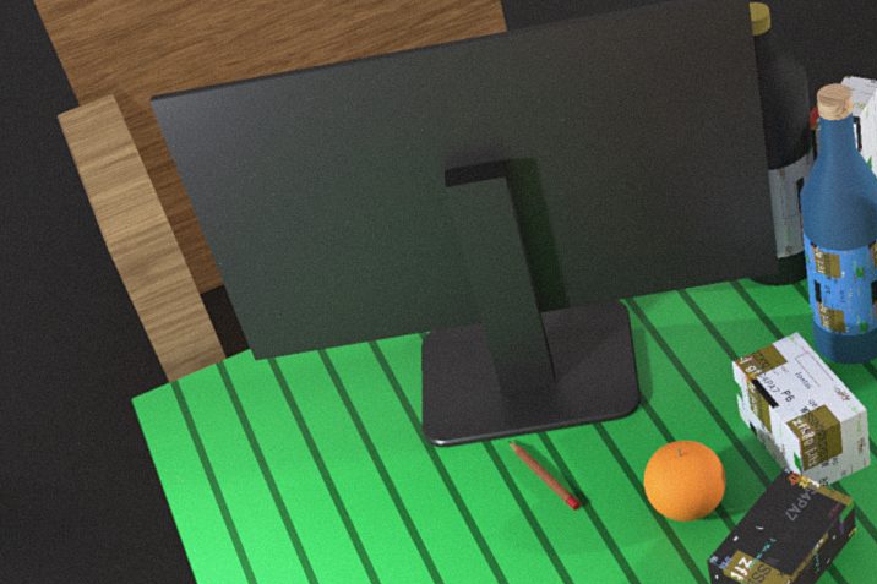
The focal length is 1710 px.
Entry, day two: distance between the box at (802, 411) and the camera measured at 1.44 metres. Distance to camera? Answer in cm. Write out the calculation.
Depth = 144.0 cm (from the question)
No estimate is needed, so the answer is 144.0 cm.
